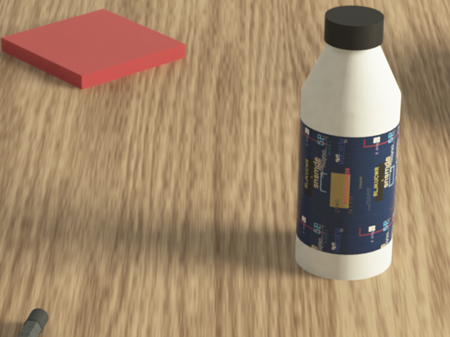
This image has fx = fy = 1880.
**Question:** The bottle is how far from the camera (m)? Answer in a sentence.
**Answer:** The depth is 0.954m.

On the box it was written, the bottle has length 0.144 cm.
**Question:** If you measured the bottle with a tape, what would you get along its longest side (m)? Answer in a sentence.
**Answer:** Roughly 0.144m. The 0.144 cm figure must have the wrong number or unit.

